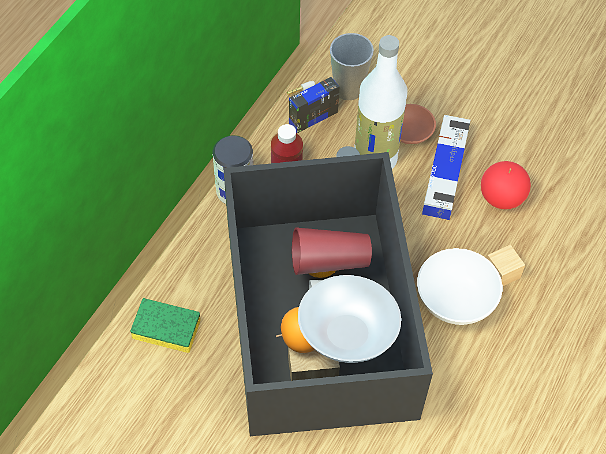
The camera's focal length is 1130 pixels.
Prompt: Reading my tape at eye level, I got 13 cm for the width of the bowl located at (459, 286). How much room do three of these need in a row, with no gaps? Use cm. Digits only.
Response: 39

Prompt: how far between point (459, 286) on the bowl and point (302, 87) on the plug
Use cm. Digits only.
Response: 48

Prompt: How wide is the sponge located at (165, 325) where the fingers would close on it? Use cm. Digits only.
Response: 7

